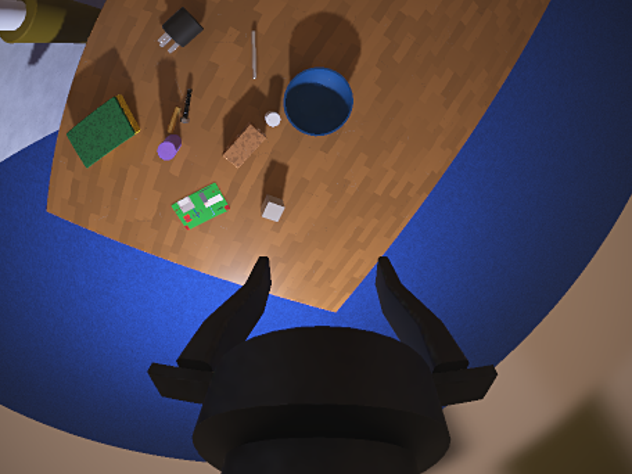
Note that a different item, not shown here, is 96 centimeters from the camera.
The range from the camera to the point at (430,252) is 181 centimeters.
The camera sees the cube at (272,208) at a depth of 45.9 centimeters.
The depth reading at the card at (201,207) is 45.6 centimeters.
